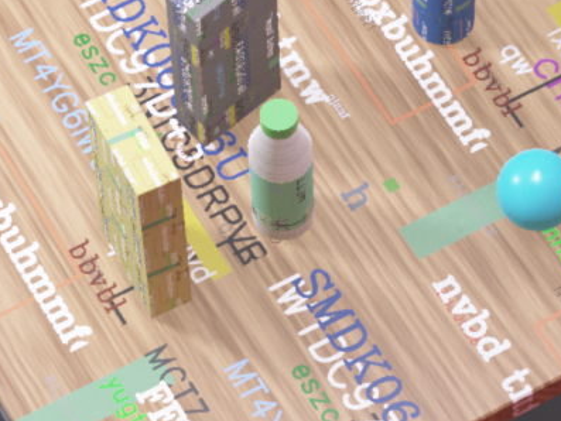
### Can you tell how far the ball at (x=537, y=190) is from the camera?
2.79m.

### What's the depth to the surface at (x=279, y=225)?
2.82m.

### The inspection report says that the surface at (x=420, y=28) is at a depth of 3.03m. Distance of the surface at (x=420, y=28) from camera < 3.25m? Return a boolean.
True

